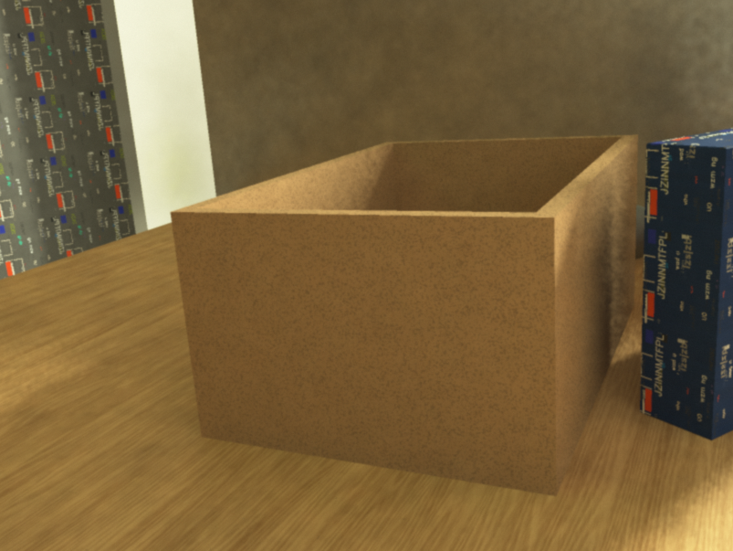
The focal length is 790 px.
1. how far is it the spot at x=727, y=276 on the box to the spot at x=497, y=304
6.2 inches.
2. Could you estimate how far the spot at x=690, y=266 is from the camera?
20.4 inches.
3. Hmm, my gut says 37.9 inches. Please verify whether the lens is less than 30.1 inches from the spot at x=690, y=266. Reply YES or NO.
YES.
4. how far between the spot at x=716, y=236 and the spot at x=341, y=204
13.9 inches.
